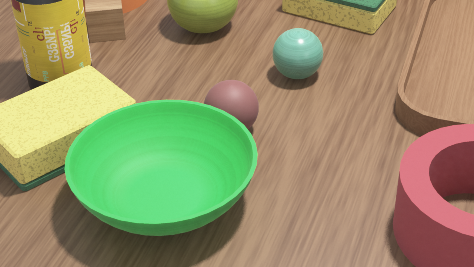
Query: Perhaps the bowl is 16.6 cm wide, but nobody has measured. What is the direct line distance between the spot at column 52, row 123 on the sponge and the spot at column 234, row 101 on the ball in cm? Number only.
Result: 13.6
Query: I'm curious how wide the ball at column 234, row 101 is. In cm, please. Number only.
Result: 4
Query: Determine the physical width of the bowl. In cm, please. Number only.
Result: 13
